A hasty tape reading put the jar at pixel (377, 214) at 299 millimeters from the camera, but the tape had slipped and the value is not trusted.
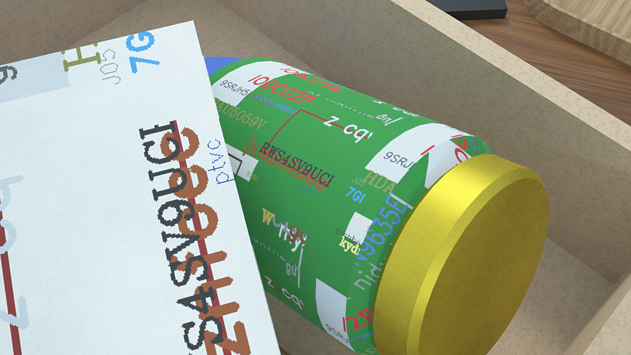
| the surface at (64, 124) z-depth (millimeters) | 185 |
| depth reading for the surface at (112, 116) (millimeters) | 186 |
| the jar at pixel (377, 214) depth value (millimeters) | 168 |
